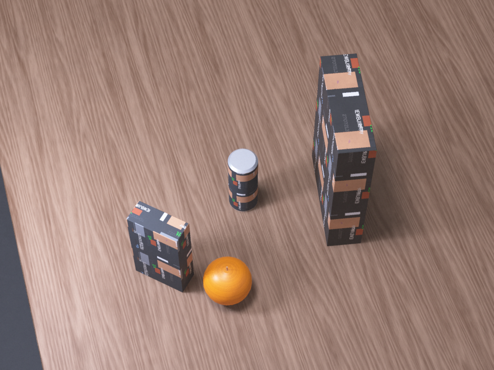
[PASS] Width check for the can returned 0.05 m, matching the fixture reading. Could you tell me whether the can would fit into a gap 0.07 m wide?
Yes.
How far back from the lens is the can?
Depth: 1.8 m.
